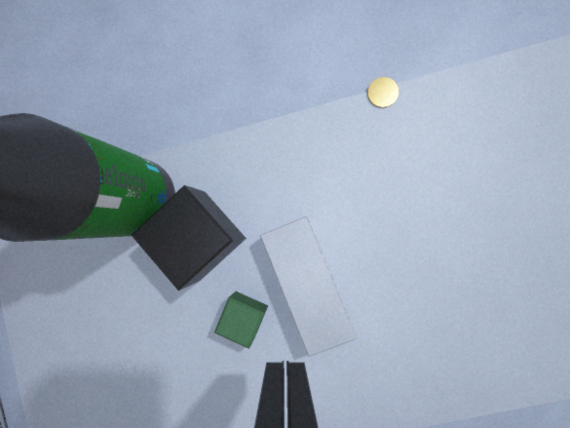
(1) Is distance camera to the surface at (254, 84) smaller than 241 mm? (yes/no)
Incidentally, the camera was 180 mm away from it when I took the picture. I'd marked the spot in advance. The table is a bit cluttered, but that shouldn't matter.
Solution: Yes
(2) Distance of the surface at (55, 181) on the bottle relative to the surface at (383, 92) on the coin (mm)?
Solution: Approx. 139 mm
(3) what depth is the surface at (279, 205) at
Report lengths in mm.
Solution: Approx. 175 mm
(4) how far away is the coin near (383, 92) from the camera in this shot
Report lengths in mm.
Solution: Approx. 171 mm
